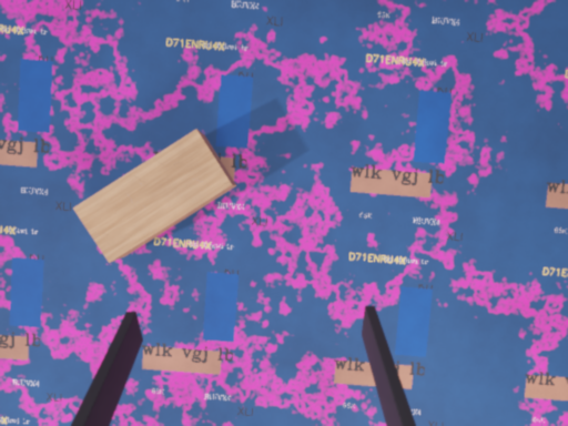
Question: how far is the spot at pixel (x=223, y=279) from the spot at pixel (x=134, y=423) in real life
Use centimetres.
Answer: 14.2 cm

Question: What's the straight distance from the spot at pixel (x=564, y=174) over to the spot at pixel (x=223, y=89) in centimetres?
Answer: 28.1 cm

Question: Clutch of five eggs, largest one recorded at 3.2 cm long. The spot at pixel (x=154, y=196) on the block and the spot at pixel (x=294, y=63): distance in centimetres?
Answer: 14.9 cm

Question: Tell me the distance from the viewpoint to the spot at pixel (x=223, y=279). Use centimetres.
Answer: 30.8 cm

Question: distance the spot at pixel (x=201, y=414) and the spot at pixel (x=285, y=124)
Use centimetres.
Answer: 24.7 cm

